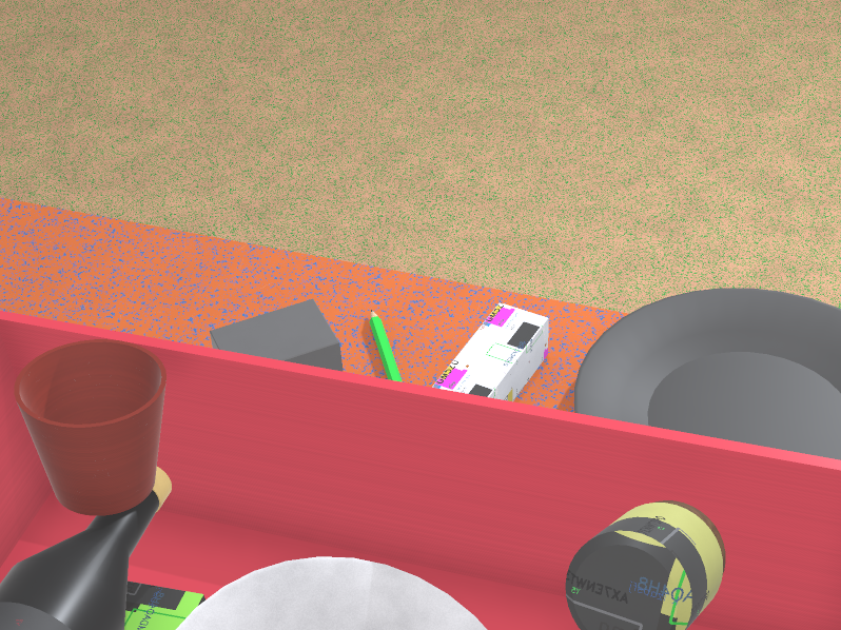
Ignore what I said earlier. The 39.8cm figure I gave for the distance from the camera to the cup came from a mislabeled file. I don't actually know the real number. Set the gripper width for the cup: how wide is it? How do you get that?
Depth ~ 81.0 cm
Endpoints: (37, 451), (163, 399)
Apparent size = sqrt((163 - 37)**2 + (451 - 399)**2) = 136 px
Focal length ~ 1380 px
Physical size = depth * apparent size / focal length = 81.0 * 136 / 1380 = 8.0 cm
